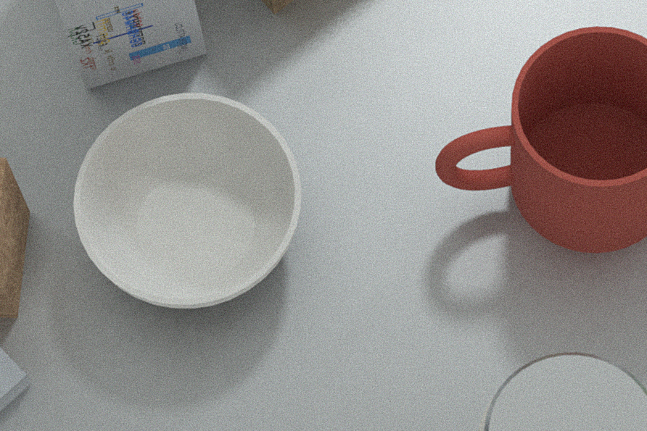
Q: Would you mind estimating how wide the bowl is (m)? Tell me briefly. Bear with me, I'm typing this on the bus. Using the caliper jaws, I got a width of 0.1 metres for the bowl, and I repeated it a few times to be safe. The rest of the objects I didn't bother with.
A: 0.1 metres
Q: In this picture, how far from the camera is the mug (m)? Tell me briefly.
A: It's 1.2 metres away.
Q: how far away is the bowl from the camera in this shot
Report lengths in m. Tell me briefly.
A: That's 1.2 metres.
